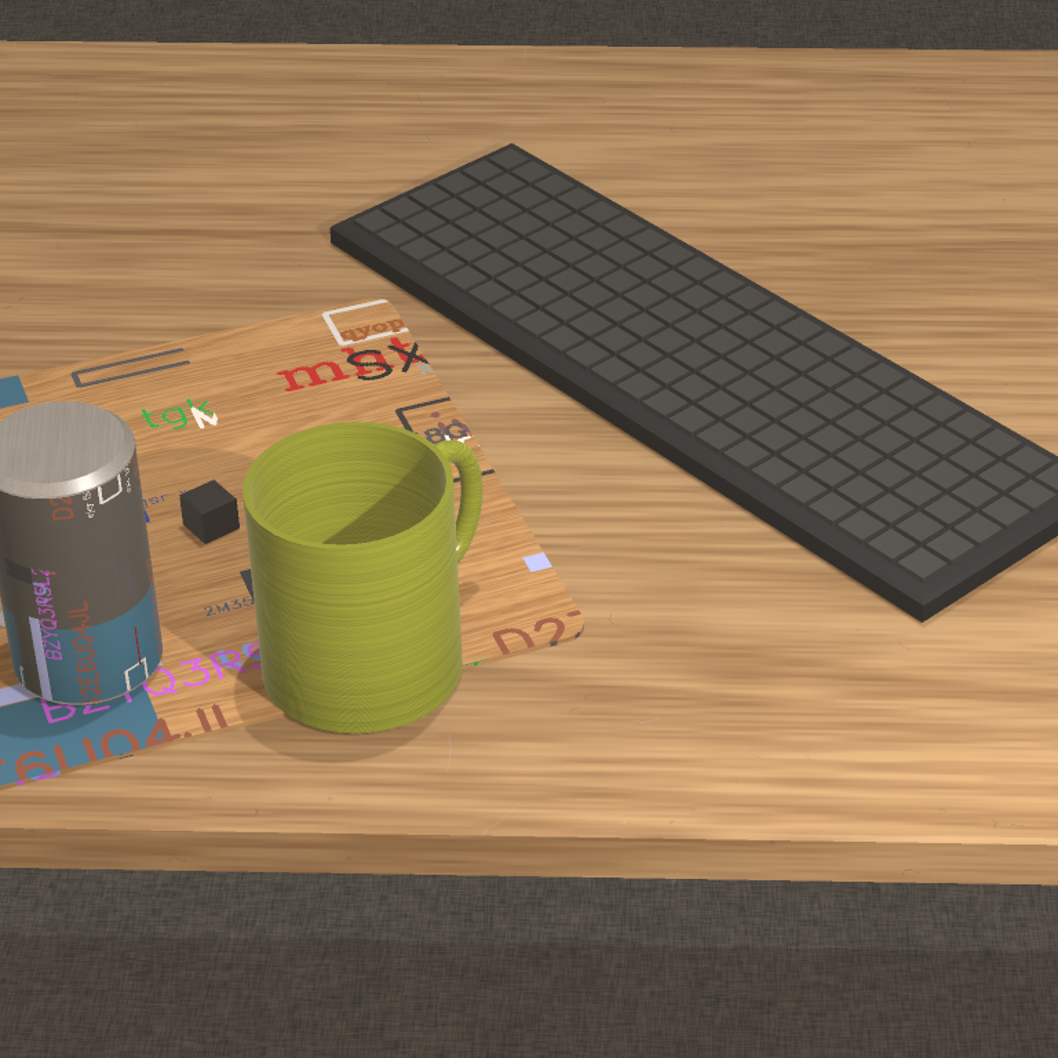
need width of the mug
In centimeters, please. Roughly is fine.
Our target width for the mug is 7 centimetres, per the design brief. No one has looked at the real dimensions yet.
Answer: 9 centimetres, roughly.
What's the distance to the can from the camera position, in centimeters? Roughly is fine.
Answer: The camera is 118 centimetres from the can.
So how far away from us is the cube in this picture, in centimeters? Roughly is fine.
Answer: 132 centimetres or so.
